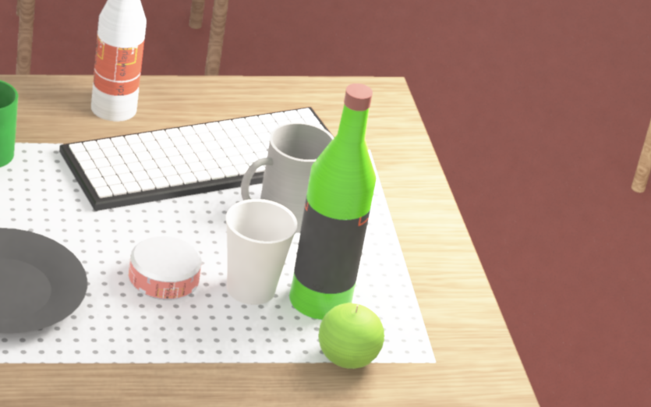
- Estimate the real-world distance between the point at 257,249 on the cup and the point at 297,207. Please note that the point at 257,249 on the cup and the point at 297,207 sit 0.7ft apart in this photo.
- From the point at 257,249 on the cup to the point at 297,207 it is 0.7ft.
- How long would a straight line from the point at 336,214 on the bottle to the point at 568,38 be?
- From the point at 336,214 on the bottle to the point at 568,38 it is 9.9ft.
